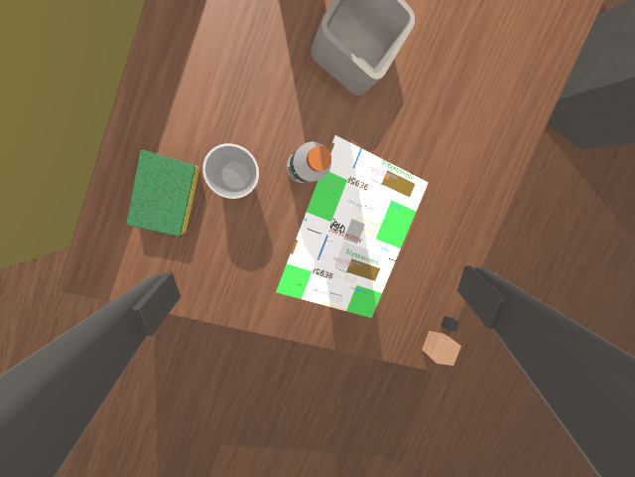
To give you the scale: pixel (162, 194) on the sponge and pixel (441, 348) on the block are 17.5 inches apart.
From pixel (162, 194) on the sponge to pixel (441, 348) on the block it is 17.5 inches.
